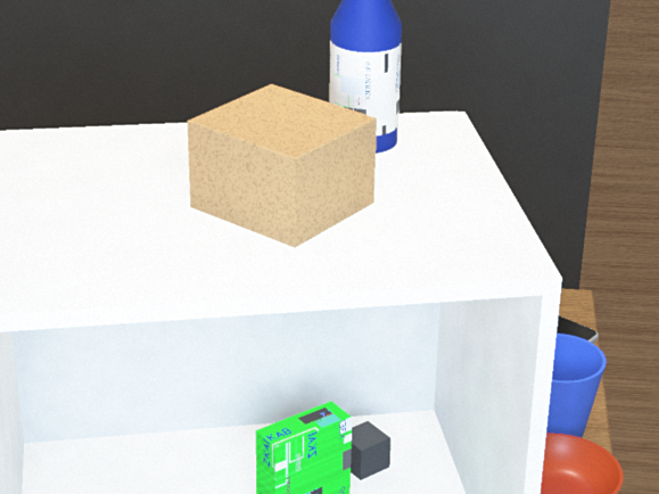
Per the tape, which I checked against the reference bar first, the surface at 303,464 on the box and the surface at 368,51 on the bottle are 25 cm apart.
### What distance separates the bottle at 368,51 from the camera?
83.3 cm from the camera.

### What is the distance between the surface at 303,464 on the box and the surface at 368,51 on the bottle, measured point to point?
Using the given value, 25 cm.

